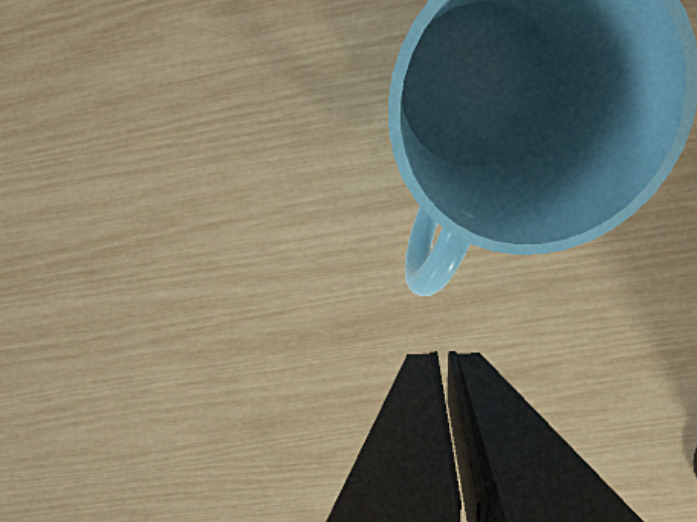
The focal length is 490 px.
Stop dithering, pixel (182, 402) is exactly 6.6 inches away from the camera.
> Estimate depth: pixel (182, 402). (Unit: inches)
6.6 inches
